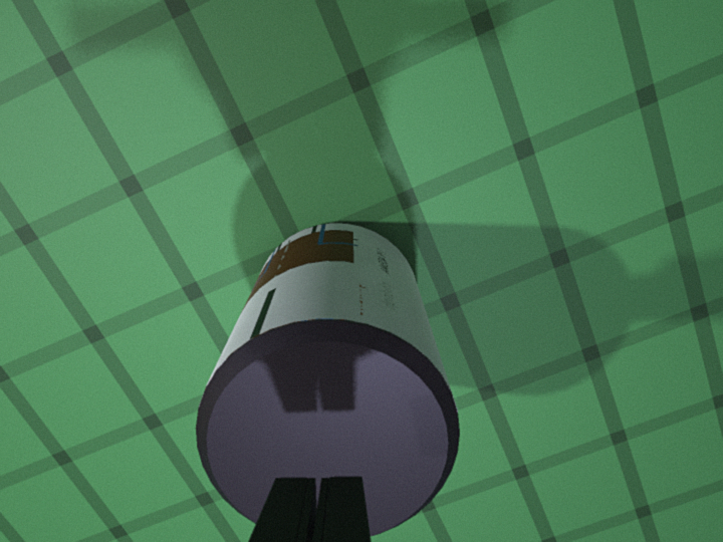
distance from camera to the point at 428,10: 21.1 cm
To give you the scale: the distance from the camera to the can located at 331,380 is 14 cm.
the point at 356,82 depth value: 22 cm
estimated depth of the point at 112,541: 29.7 cm
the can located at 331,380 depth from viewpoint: 14 cm
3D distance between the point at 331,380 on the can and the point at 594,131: 16.4 cm
